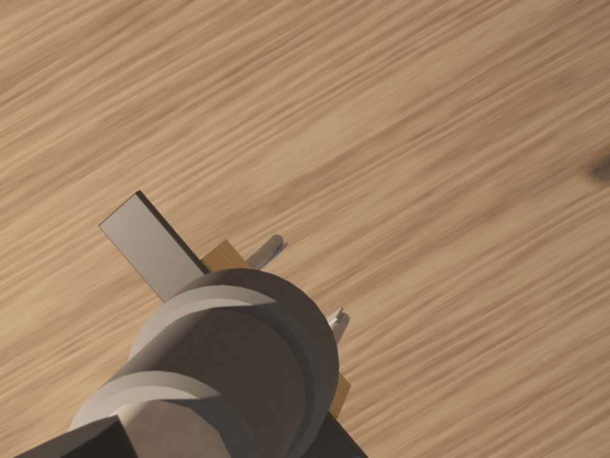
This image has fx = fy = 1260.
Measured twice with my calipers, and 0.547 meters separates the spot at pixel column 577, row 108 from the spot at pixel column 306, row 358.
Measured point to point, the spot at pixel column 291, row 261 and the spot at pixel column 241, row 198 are 0.063 meters apart.
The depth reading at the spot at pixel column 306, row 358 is 0.501 meters.
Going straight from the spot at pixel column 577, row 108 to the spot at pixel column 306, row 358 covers 0.547 meters.
